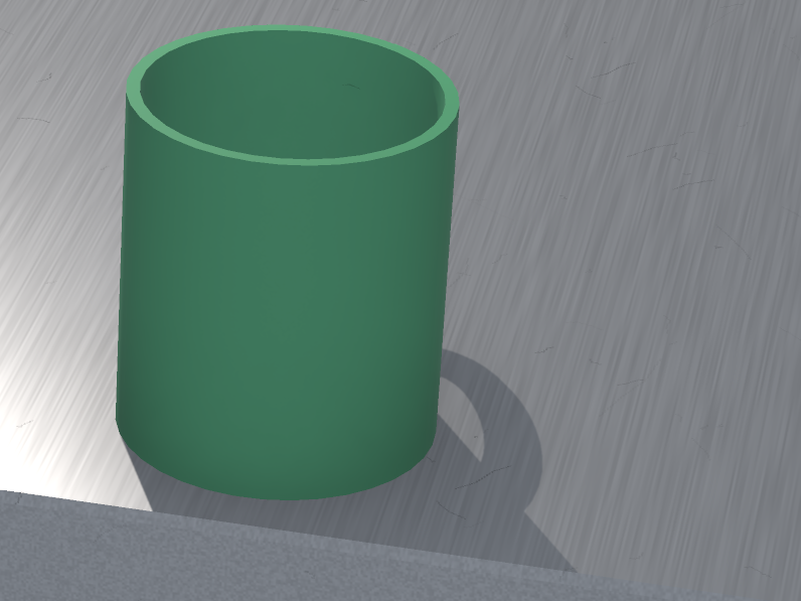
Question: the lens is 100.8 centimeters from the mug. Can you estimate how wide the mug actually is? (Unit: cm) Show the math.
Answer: Distance = 100.8 cm (from the question)
Opposite edges: (121, 256), (447, 269)
Apparent size = √((447 − 121)² + (269 − 256)²) = 326 px
Focal length ≈ 4190 px
Physical size = distance × apparent size / focal length = 100.8 × 326 / 4190 = 7.8 cm
